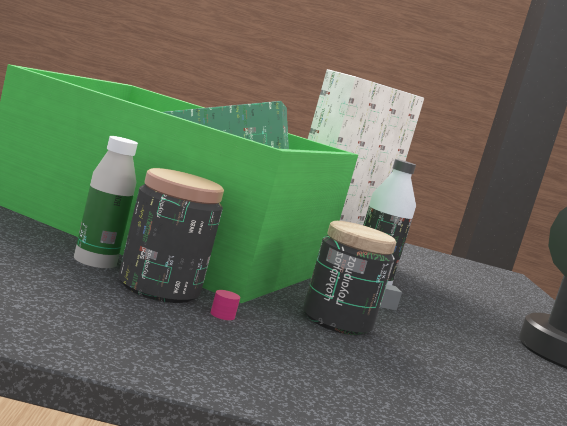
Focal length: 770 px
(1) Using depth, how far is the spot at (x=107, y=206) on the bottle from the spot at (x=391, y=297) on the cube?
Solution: 37.8 cm.
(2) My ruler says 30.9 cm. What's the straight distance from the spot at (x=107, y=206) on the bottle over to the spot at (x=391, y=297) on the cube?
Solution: 30.9 cm.
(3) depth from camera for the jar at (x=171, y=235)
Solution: 61.3 cm.
